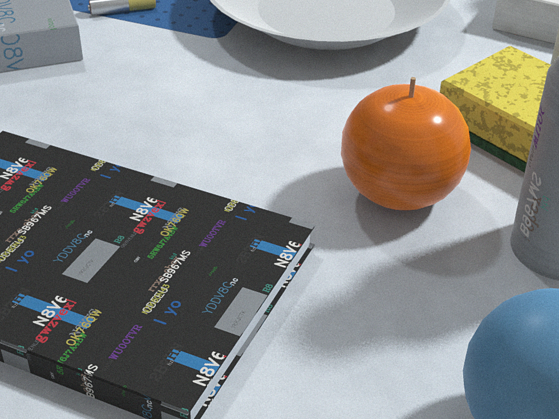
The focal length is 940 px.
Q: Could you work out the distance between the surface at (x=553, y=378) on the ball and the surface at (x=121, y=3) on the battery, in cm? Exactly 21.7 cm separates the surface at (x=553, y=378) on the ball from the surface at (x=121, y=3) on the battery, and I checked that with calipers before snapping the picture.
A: 21.7 cm, as you mentioned.
